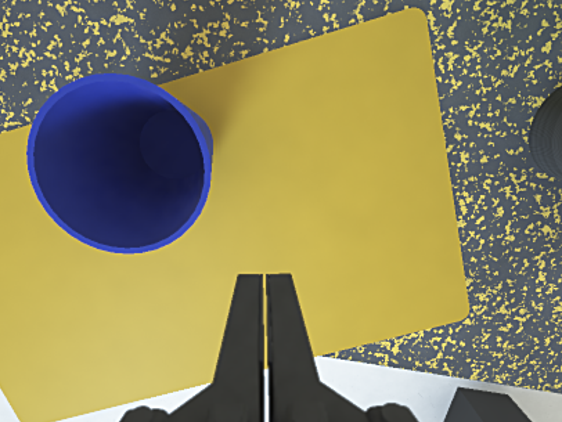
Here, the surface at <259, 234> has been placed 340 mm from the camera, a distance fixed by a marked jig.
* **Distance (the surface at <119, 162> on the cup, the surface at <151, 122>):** 54 mm.
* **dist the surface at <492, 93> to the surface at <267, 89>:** 210 mm.
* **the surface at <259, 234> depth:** 340 mm.
